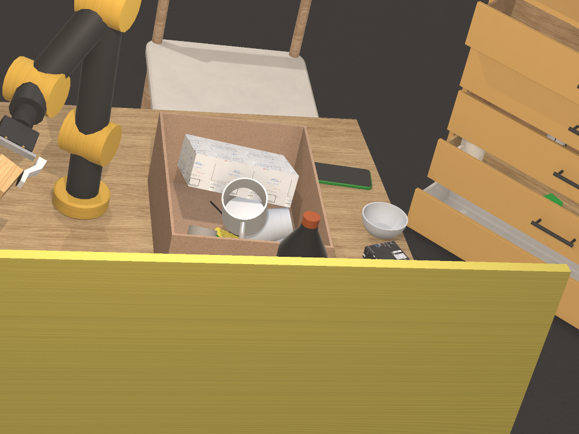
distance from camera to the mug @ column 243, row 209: 3.12 metres.
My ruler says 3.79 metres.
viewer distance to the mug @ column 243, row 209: 3.79 metres.
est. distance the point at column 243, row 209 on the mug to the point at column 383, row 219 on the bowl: 0.46 metres.
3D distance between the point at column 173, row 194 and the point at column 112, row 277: 1.07 metres.
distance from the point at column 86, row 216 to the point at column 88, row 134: 0.22 metres.
